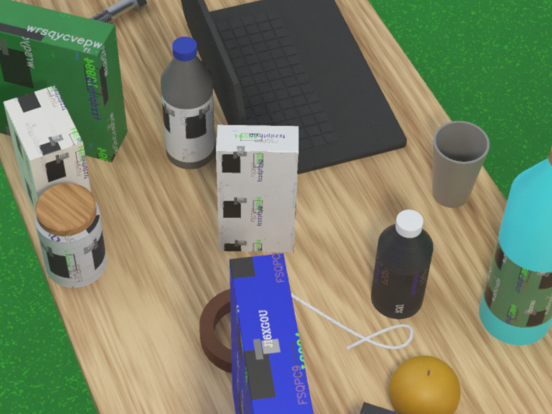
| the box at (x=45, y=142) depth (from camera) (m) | 1.47 |
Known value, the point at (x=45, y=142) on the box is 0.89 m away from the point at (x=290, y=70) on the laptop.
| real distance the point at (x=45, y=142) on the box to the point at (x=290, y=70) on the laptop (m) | 0.89 |
